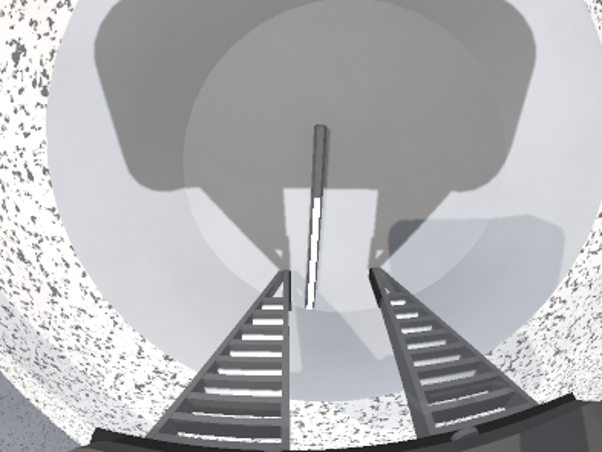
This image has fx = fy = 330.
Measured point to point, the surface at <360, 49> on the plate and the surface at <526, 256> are 3.7 in apart.
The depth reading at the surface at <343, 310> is 4.9 in.
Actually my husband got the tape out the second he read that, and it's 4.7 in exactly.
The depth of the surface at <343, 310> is 4.7 in.
